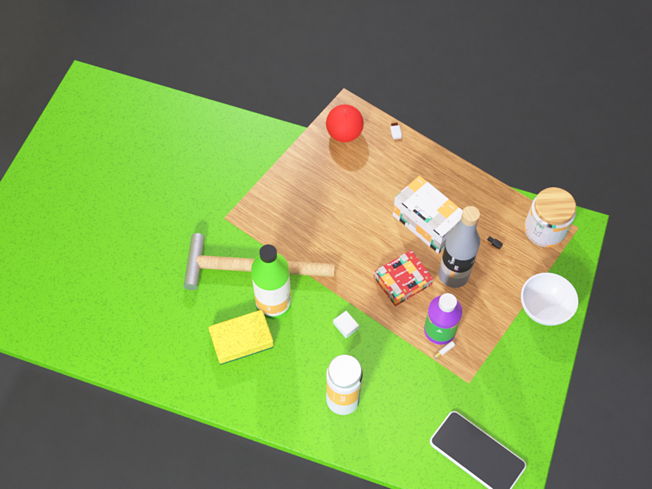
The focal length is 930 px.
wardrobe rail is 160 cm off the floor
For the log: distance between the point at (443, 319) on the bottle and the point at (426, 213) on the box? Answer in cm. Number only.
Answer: 23
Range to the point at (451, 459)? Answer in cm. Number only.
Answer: 161
